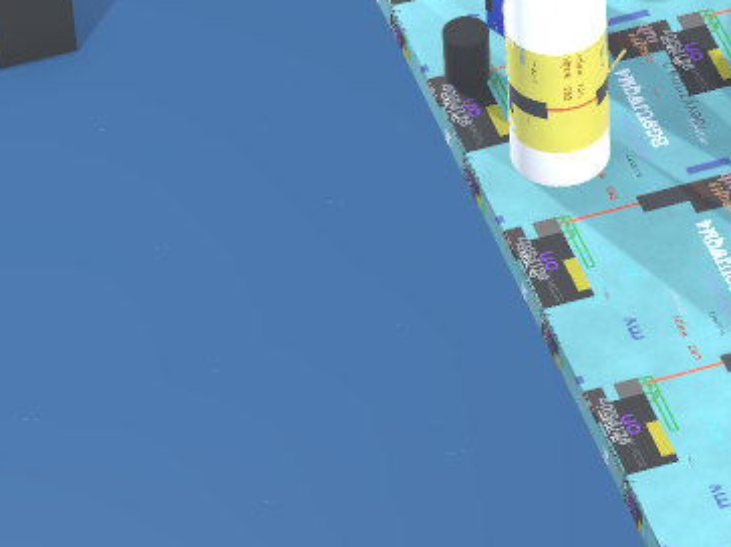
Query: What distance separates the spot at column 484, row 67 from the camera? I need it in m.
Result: 5.06
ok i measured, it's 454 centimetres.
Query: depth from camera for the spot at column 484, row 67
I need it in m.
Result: 4.54
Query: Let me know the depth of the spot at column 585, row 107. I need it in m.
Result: 4.41
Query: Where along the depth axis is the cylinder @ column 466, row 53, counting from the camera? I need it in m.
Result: 4.52
